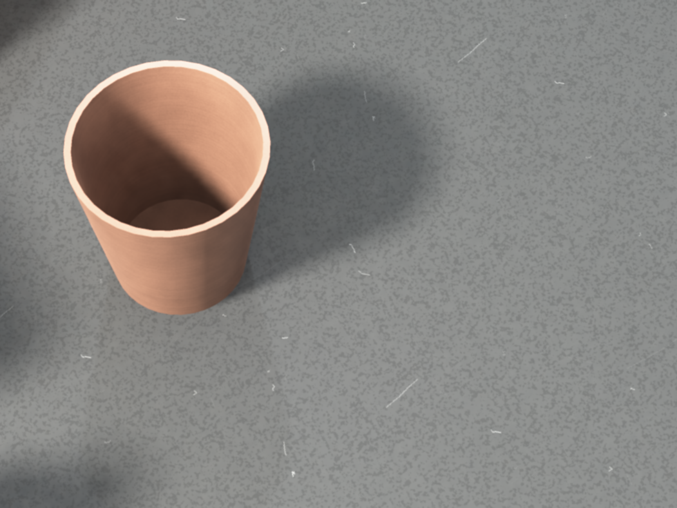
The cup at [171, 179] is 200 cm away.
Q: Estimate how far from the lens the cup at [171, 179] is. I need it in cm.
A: 200cm
